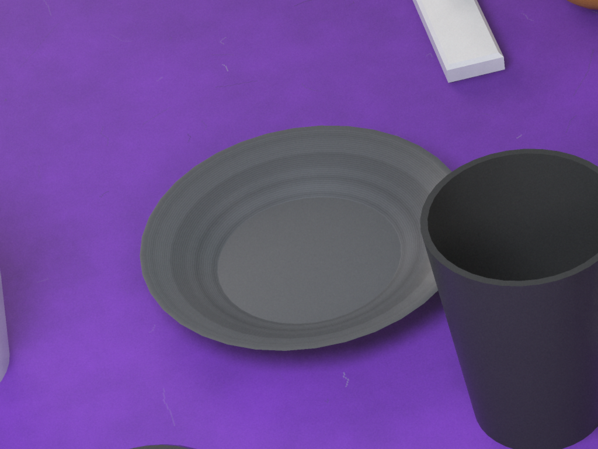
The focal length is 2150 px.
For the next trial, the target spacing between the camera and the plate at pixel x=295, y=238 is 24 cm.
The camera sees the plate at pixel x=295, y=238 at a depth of 102.3 cm.
